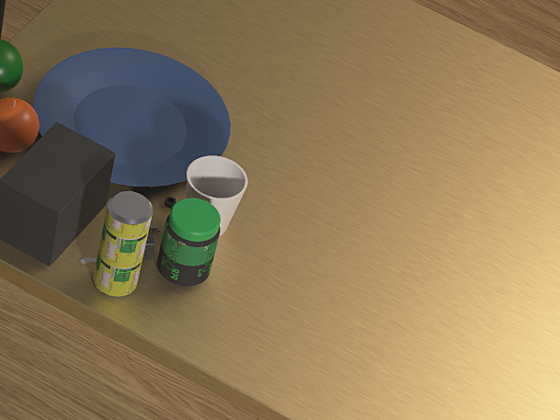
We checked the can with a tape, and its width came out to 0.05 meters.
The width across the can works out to 0.05 meters.
